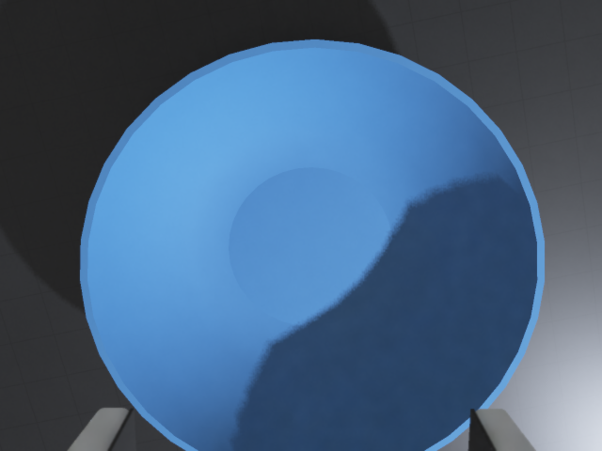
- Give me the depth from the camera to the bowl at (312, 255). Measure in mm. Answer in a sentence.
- It's roughly 317 millimetres from the lens.
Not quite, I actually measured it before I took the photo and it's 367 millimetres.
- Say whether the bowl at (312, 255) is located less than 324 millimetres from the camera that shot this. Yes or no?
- No.
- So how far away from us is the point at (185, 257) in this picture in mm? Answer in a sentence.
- It's 359 millimetres away.
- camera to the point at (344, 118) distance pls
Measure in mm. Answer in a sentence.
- It's 338 millimetres away.
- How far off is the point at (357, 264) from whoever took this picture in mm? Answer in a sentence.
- That's 368 millimetres.
